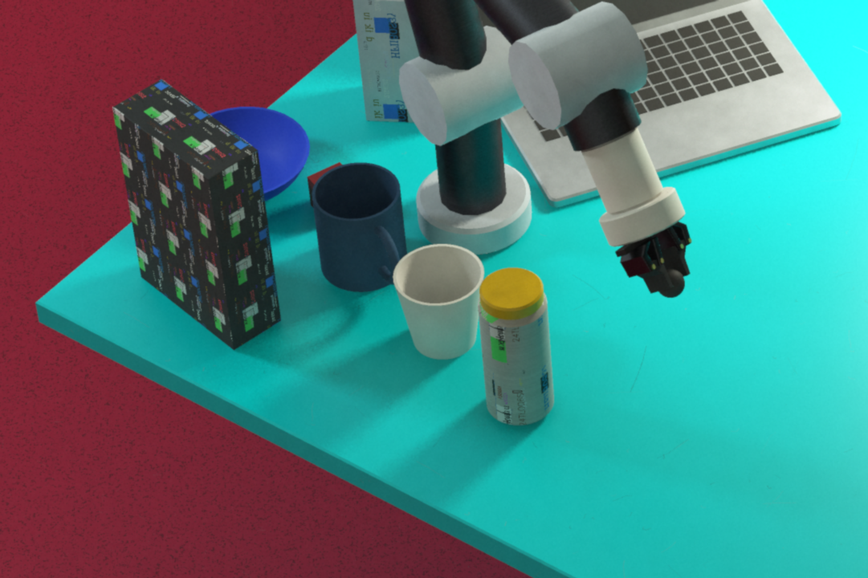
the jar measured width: 0.06 meters.
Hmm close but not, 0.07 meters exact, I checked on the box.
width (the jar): 0.07 meters.
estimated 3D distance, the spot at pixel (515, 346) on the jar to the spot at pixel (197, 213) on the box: 0.37 meters.
